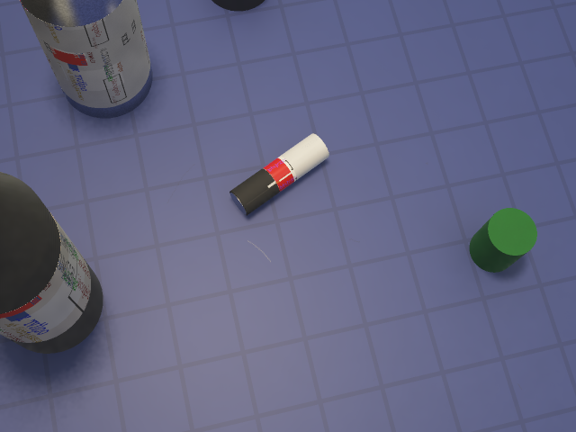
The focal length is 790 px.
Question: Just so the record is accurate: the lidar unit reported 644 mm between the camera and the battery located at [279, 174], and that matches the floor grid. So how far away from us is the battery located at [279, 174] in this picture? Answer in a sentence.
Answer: The answer is 644 mm.

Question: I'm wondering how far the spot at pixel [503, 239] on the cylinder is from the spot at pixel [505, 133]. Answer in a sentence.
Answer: It comes to 129 mm.

